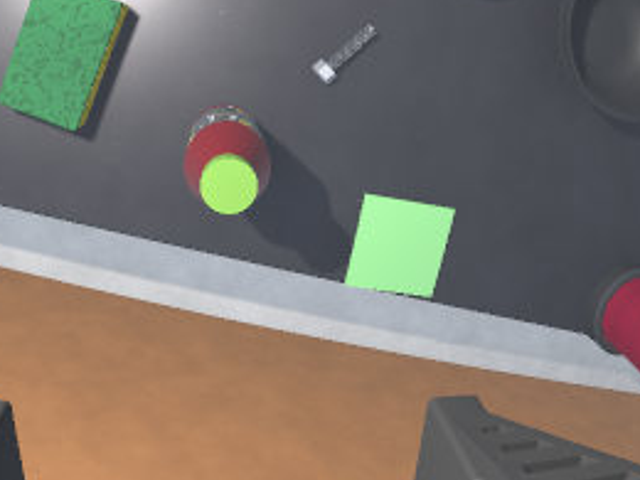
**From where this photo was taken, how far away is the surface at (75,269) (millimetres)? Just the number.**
1106

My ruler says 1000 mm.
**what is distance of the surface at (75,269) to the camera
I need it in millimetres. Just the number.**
1000

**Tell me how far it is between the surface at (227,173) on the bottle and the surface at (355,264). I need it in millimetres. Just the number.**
197

